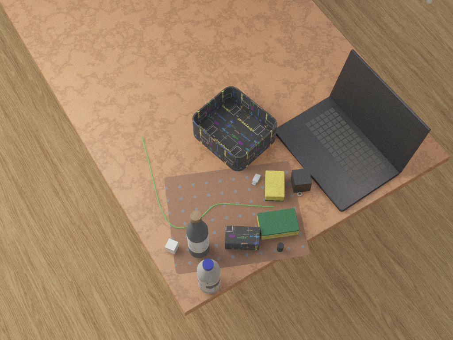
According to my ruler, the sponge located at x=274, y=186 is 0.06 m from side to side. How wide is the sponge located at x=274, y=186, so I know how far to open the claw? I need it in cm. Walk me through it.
Real size = 6.0 cm (your figure)
There's nothing to calculate: the width is 6.0 cm.
